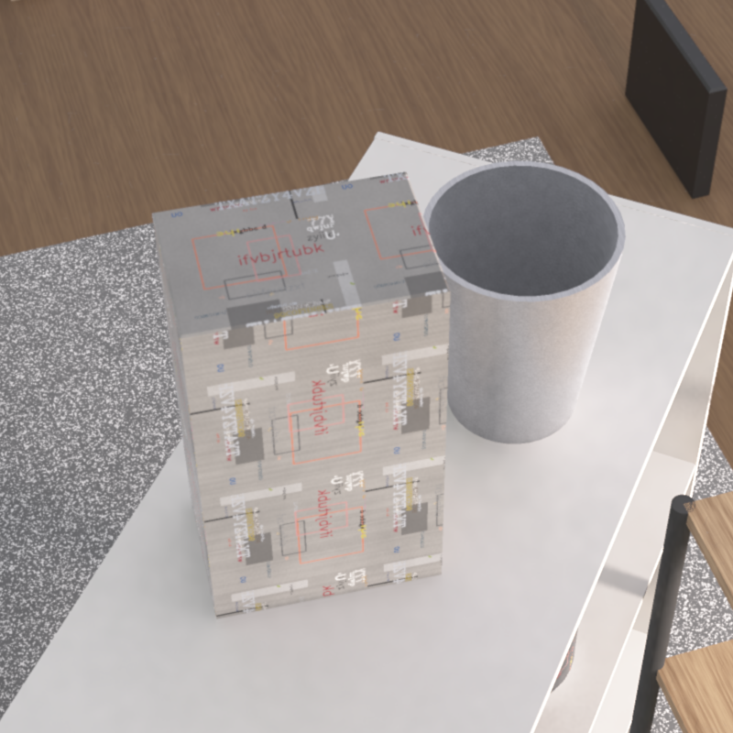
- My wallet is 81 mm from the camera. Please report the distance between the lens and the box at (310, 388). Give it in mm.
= 668
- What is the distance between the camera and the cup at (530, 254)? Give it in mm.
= 822
